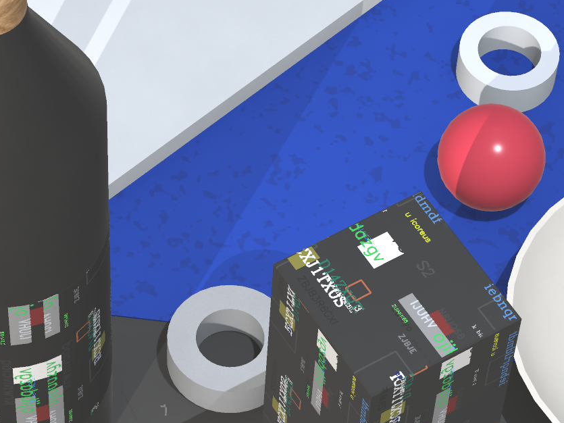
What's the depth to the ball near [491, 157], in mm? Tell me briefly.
Roughly 1282 millimeters.
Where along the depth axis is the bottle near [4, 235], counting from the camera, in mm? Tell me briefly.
It's 1053 millimeters away.
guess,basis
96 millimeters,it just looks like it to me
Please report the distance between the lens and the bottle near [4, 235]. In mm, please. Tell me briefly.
The camera is 1053 millimeters from the bottle near [4, 235].
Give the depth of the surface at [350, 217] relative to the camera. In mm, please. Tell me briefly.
Roughly 1316 millimeters.
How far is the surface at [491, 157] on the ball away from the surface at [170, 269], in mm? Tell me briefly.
Estimated: 163 millimeters.
